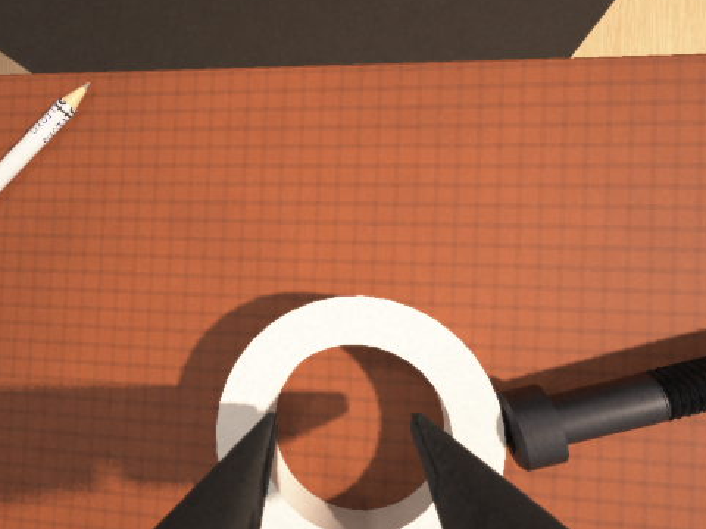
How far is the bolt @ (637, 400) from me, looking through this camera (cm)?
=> about 17.3 cm
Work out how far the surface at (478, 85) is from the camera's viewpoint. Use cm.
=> about 21.3 cm
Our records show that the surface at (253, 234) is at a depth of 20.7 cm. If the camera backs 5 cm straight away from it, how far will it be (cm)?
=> 25.7 cm
